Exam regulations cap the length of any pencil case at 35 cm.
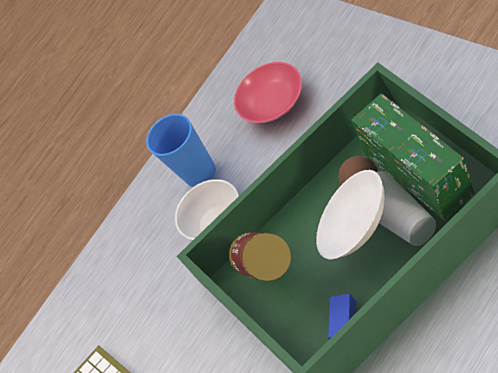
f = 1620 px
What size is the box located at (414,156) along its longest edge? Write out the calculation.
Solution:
Depth ~ 219.4 cm
Opposite edges: (360, 112), (467, 199)
Size in the image = sqrt((467 - 360)**2 + (199 - 112)**2) = 138 px
True size = depth * size in the image / focal length = 219.4 * 138 / 1620 = 18.7 cm
